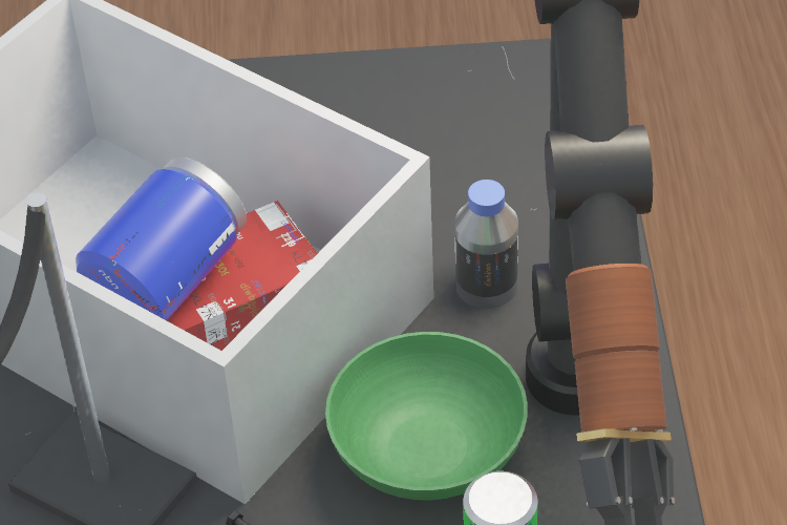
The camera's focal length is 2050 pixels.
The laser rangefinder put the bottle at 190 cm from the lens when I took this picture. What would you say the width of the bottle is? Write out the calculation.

Distance = 190.0 cm (your figure)
Edges: (455, 244), (517, 244)
Apparent span = 517 − 455 = 62 px
Real span = distance × apparent span / focal length = 190.0 × 62 / 2050 = 5.7 cm
